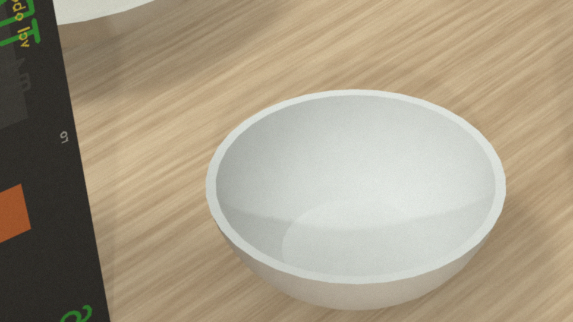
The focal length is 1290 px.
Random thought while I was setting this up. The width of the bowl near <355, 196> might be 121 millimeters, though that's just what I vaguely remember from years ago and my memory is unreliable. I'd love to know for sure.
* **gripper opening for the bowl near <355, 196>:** 86 millimeters
